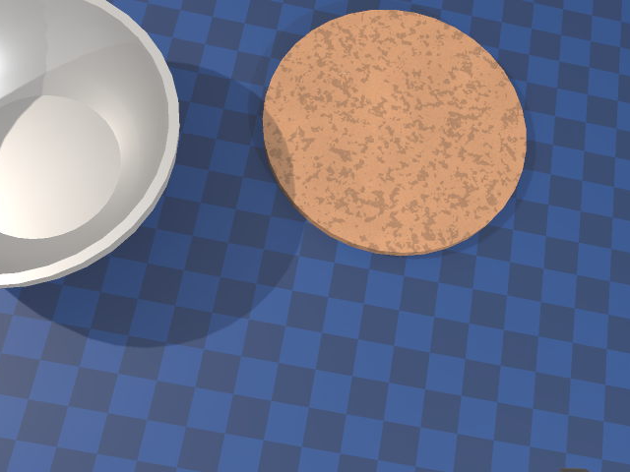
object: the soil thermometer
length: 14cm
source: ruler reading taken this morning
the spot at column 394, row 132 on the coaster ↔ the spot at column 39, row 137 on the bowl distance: 12cm
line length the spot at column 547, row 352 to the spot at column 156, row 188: 14cm
